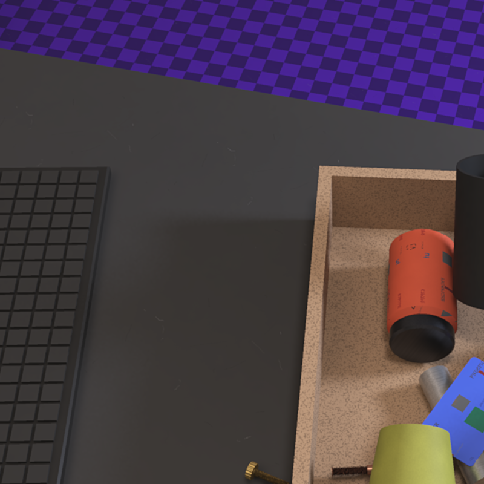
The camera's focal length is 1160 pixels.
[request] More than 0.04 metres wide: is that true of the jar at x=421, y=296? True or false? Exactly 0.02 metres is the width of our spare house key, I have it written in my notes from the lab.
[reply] True.
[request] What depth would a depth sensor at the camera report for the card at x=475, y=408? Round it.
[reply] Roughly 0.95 metres.
